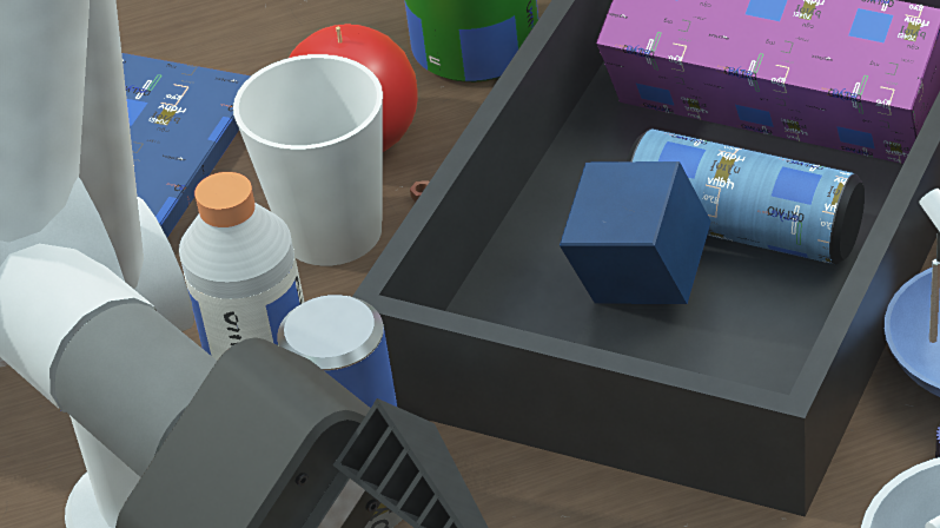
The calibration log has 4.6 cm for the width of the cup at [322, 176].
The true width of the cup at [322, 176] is 4.6 cm.
